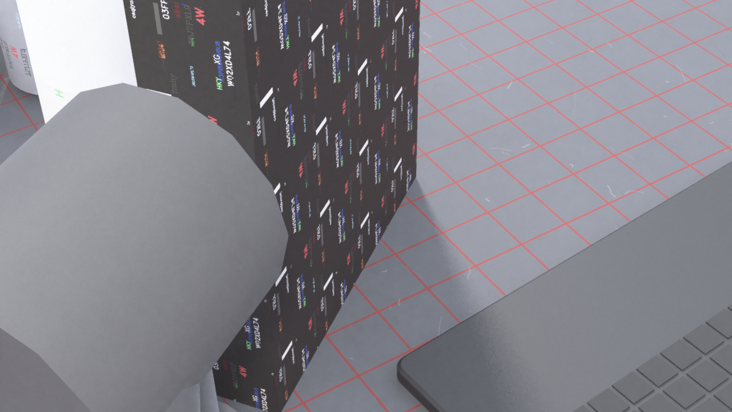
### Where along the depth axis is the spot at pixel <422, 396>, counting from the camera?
64.4 centimeters.

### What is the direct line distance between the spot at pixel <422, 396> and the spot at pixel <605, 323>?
11.7 centimeters.

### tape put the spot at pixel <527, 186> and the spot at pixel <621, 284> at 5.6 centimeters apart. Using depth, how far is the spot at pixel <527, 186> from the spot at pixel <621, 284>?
5.6 centimeters.

